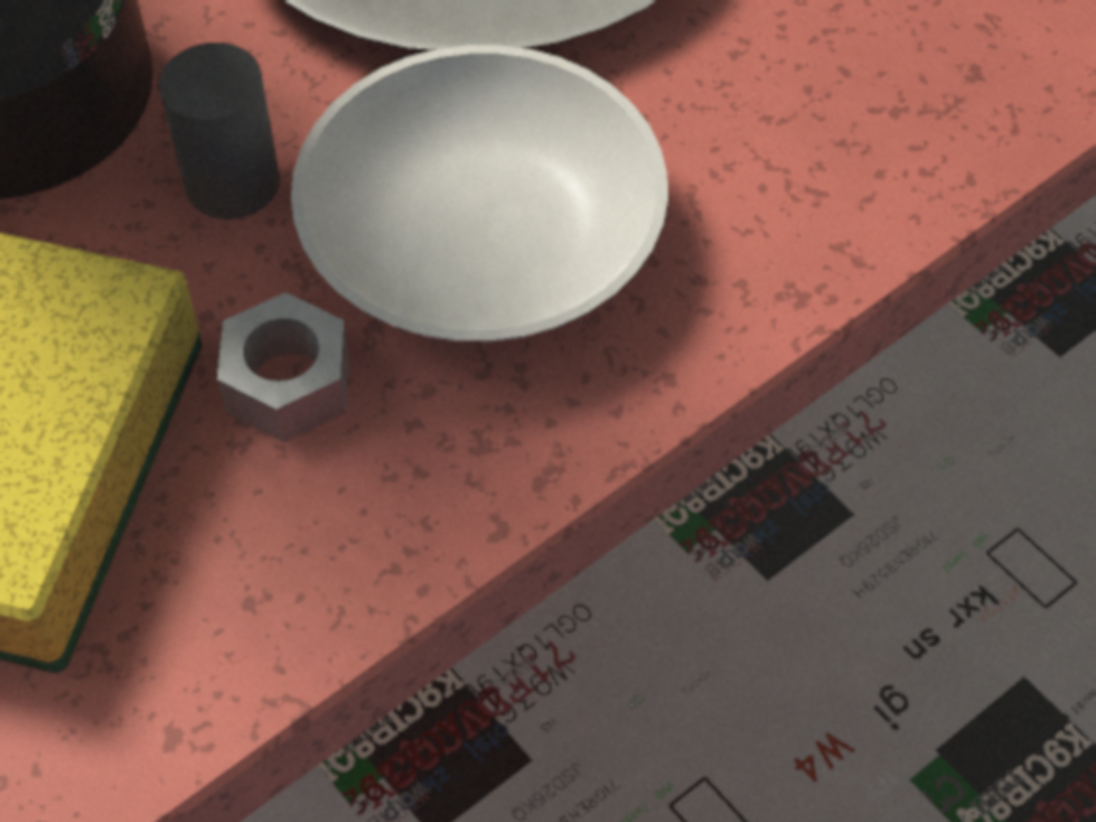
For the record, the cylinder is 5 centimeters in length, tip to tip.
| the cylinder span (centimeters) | 5 |
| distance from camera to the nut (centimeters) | 52 |
